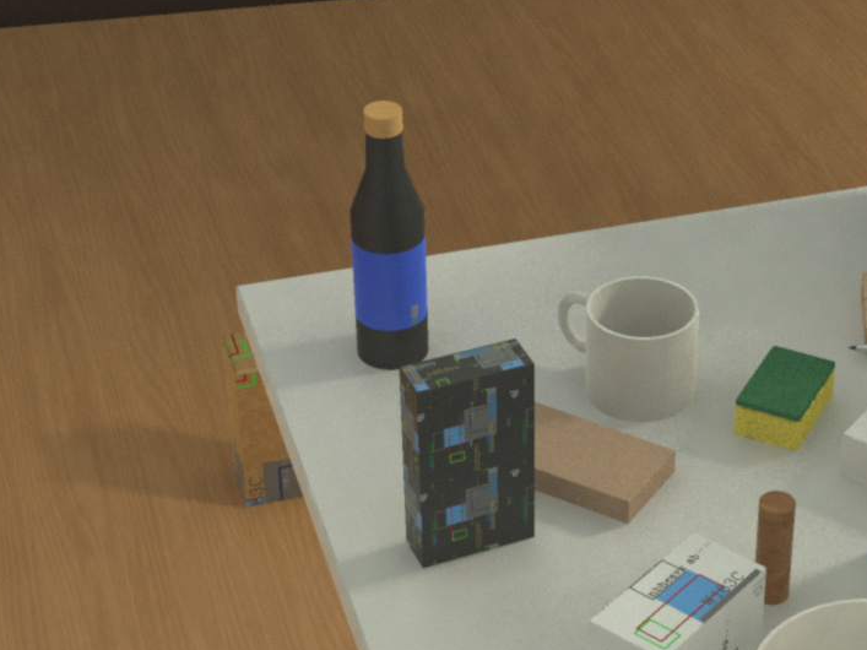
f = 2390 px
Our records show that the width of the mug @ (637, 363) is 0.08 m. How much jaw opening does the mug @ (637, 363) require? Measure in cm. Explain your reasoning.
Physical size = 8.0 cm (your figure)
Answer: 8.0 cm
